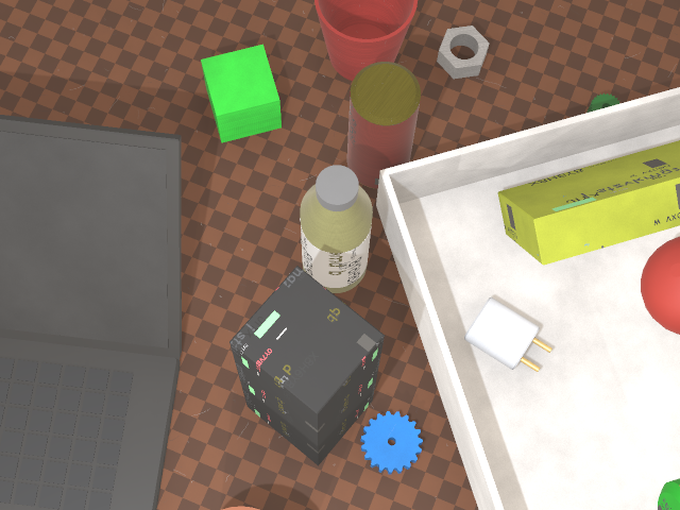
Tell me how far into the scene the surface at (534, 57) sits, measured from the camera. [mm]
1077 mm

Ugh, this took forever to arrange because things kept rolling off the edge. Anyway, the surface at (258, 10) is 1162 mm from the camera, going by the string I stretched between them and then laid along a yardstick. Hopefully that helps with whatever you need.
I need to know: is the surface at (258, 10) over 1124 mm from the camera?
yes

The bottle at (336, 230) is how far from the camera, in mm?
939 mm

